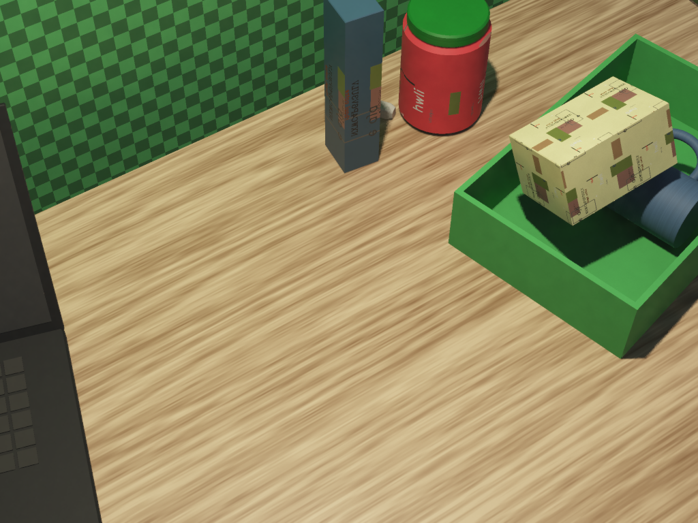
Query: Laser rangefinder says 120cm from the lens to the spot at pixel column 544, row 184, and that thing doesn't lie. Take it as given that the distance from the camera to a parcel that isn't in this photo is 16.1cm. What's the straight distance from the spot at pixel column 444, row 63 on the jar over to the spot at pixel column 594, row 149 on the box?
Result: around 22.5cm
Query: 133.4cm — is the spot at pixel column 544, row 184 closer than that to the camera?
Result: yes
